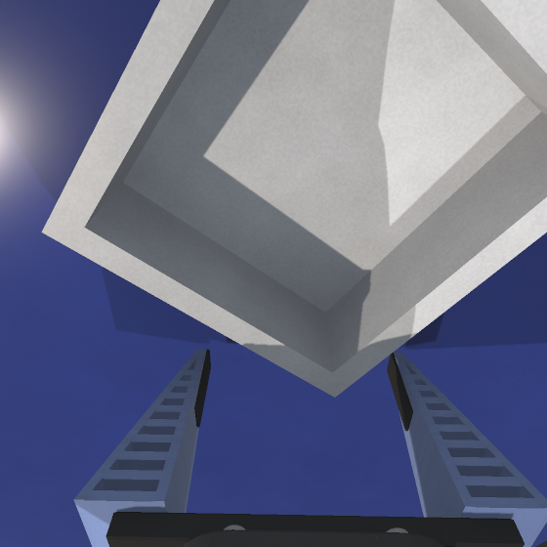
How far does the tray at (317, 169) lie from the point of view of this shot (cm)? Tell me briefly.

Somewhere near 11.9 cm.

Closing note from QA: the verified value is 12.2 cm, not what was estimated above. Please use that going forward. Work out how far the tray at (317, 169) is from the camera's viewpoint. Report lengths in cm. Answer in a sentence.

I'll go with the given 12.2 cm.

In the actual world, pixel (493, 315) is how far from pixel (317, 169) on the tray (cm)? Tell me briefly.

8.6 cm

